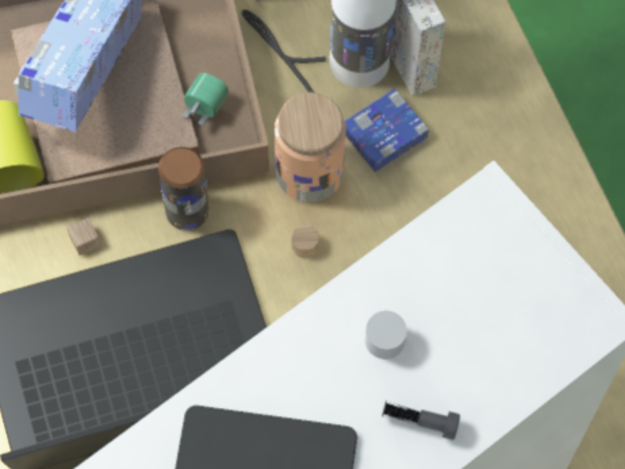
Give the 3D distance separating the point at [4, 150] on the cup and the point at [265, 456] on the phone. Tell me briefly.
That's roughly 0.72 meters.

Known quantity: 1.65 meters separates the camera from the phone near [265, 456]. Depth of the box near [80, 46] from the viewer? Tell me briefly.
It's 2.21 meters away.

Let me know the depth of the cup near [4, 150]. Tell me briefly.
That's 2.22 meters.

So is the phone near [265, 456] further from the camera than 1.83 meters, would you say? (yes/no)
No

